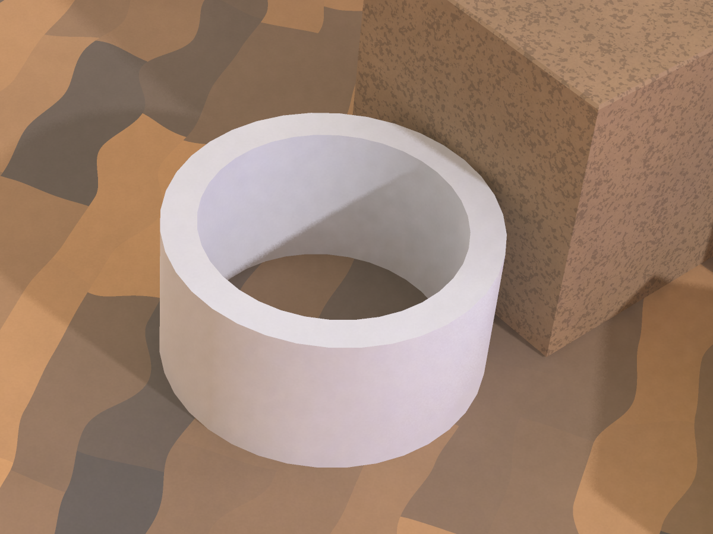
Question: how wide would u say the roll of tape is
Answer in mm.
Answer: Edge to edge, the roll of tape spans 93 mm.

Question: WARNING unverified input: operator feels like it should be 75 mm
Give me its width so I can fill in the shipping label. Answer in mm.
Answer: The width across the roll of tape works out to 93 mm.

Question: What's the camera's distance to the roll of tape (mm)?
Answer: The scene depth at the roll of tape is 491 mm.

